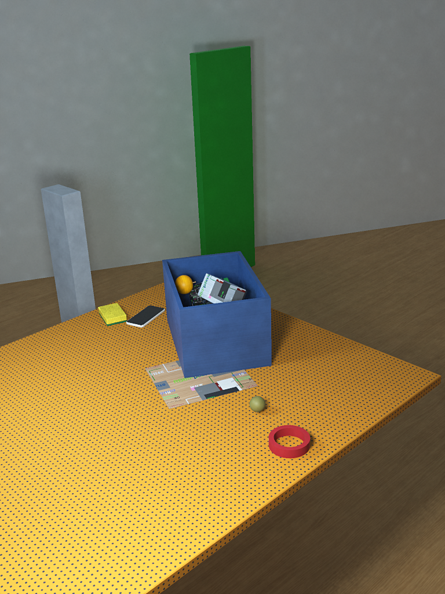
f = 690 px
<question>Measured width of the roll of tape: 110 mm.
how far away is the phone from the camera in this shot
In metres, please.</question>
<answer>2.65 metres</answer>
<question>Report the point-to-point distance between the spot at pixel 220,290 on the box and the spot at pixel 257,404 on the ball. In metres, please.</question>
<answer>0.45 metres</answer>
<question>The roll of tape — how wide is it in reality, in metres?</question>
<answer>0.11 metres</answer>
